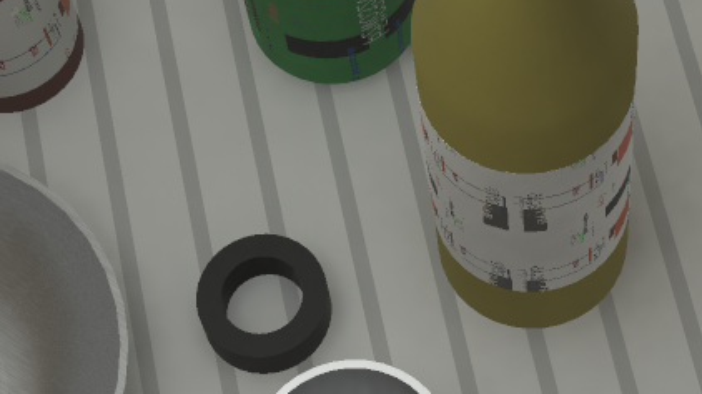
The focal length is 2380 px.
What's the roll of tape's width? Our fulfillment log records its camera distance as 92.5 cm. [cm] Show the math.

Depth = 92.5 cm, as given
Edges: (201, 324), (326, 282)
Apparent size = sqrt((326 - 201)**2 + (324 - 282)**2) = 132 px
Real size = depth * apparent size / focal length = 92.5 * 132 / 2380 = 5.1 cm
